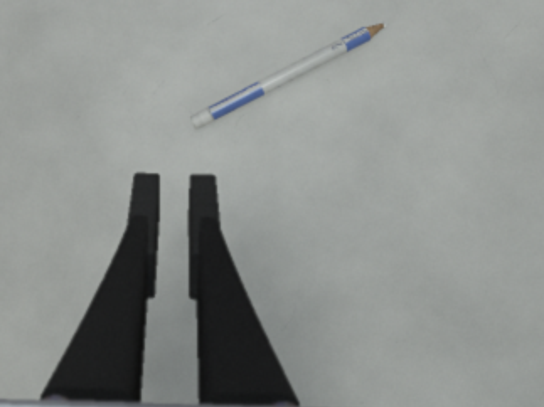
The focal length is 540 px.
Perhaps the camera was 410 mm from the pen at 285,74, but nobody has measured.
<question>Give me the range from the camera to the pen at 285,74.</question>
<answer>320 mm.</answer>
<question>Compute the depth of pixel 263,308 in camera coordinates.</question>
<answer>335 mm.</answer>
